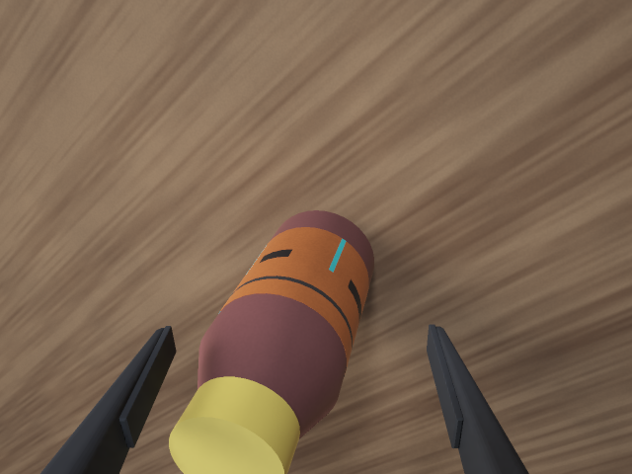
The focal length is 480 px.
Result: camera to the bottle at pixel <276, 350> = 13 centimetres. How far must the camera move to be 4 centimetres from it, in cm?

9

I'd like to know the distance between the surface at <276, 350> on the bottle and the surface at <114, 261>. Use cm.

14

